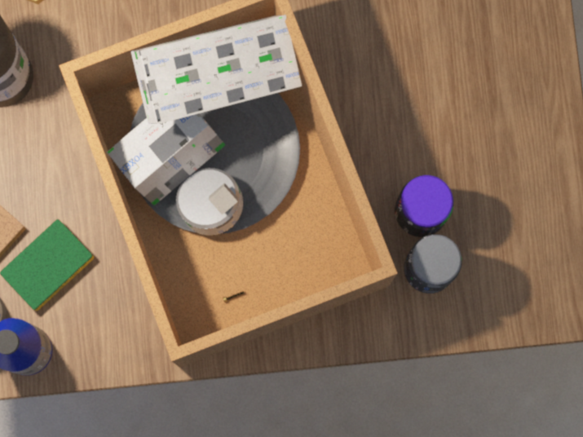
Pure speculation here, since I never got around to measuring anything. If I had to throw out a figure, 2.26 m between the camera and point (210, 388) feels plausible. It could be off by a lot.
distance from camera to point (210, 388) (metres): 2.97
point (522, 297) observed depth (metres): 2.31
